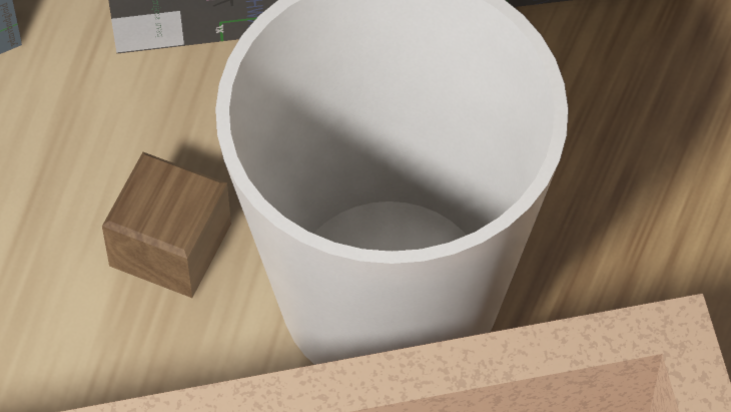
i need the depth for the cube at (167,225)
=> 62.9 centimeters.
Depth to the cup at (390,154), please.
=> 64 centimeters.
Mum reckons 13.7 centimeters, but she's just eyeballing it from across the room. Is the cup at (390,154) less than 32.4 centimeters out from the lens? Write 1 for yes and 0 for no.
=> 0
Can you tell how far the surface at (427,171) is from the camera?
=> 64.2 centimeters.
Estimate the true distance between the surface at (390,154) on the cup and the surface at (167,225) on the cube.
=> 5.9 centimeters.
